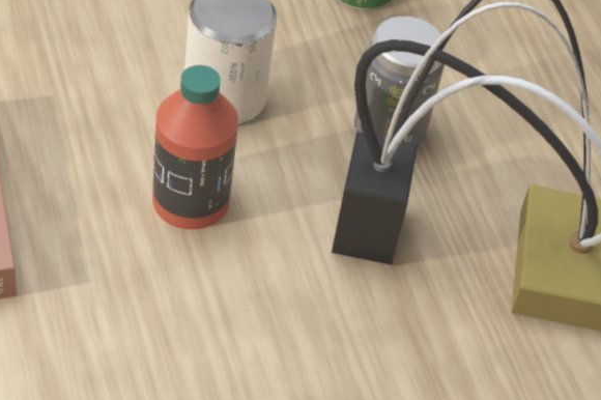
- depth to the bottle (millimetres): 1043
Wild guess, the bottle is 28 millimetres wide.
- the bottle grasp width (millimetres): 62
